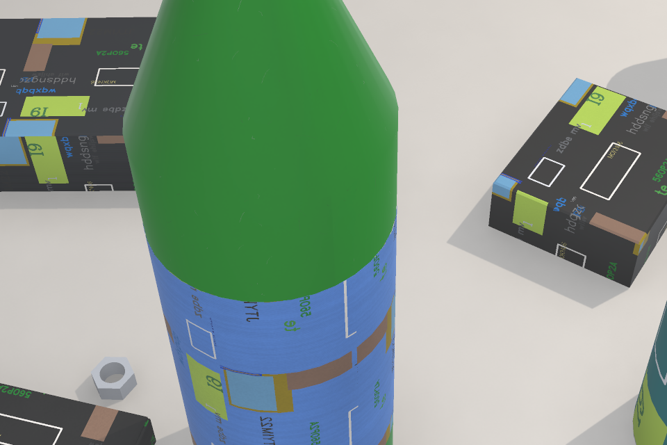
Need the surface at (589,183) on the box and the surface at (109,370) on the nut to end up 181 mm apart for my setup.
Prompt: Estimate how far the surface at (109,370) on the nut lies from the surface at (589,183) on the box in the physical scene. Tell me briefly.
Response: Roughly 228 mm in a straight line.

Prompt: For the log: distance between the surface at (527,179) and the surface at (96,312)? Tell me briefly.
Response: Somewhere around 204 mm.

